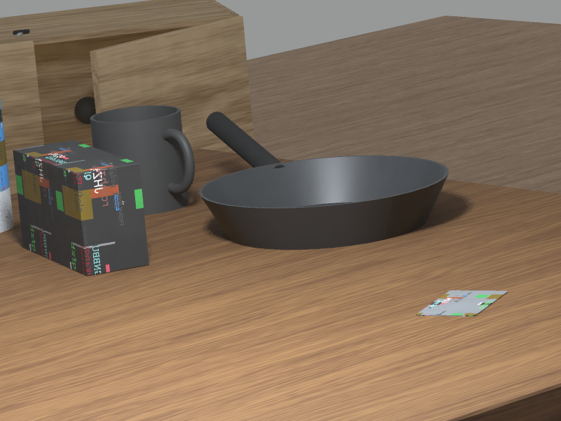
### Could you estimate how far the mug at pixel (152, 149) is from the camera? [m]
Around 3.36 m.

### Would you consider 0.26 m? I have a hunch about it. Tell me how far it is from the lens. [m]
Around 3.36 m.

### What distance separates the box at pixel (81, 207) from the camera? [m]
Around 3.1 m.

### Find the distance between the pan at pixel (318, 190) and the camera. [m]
Around 3.33 m.

